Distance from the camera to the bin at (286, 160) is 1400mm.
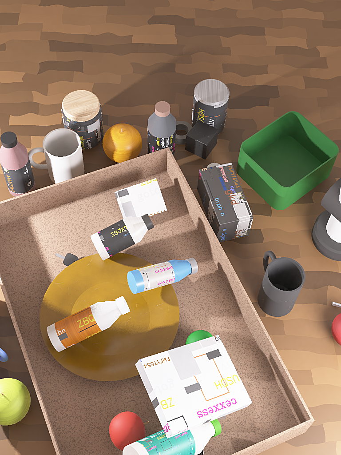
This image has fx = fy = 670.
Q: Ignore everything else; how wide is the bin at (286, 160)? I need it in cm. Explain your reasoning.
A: Depth ~ 140.0 cm (your figure)
Edges: (249, 186), (322, 132)
Apparent size = sqrt((322 - 249)**2 + (186 - 132)**2) = 91 px
Actual size = depth * apparent size / focal length = 140.0 * 91 / 670 = 19.0 cm
